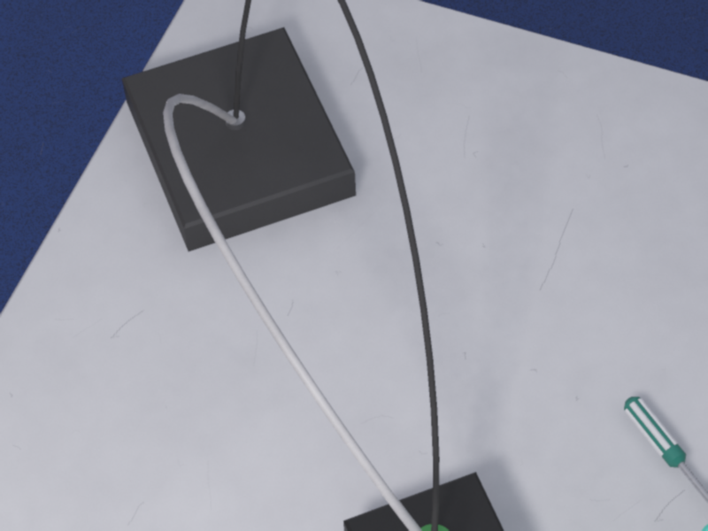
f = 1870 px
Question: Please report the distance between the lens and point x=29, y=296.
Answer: 1161 mm.

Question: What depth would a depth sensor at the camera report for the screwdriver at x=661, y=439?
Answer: 1079 mm.

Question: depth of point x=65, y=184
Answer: 2031 mm.

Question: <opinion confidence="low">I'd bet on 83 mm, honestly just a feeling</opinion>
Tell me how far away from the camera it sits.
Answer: 2031 mm.

